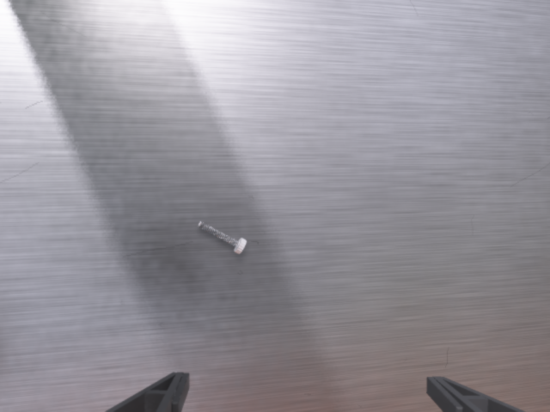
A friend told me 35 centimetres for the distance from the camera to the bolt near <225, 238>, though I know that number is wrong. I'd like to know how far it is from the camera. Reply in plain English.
The bolt near <225, 238> has a depth from the camera of 19.1 centimetres.
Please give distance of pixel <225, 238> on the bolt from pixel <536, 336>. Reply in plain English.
Pixel <225, 238> on the bolt and pixel <536, 336> are 18.5 centimetres apart.
